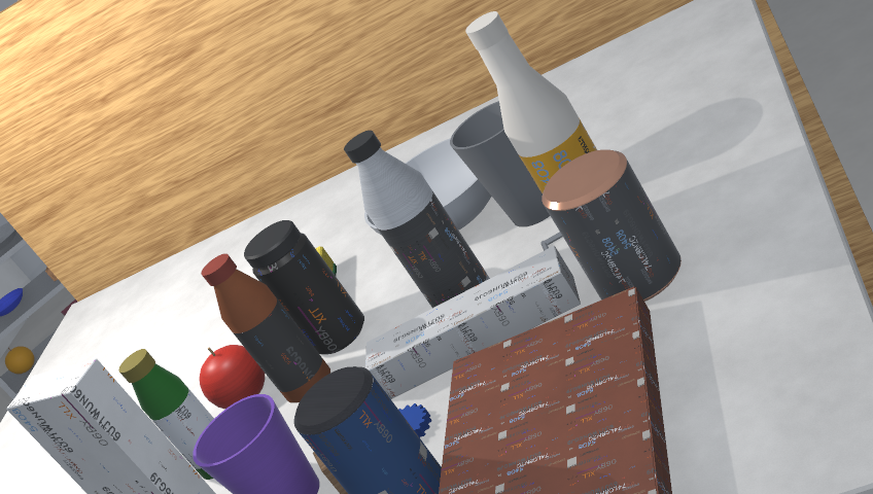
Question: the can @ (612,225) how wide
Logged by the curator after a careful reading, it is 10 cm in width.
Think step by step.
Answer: Real size ~ 10.0 cm, as given
Answer: 10.0 cm
